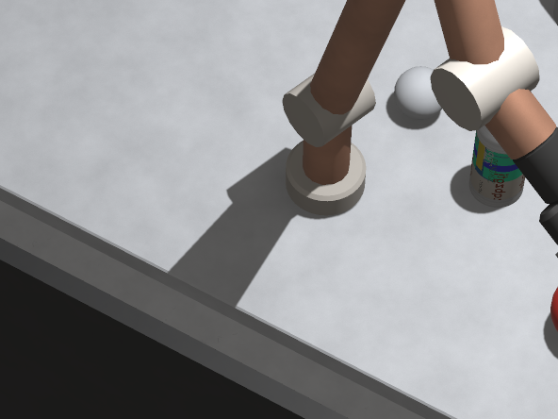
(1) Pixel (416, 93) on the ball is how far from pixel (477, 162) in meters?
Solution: Approximately 0.11 m
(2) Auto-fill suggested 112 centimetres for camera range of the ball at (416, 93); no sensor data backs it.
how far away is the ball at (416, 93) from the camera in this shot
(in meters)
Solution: Approximately 2.5 m
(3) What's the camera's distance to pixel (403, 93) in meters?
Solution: Approximately 2.51 m
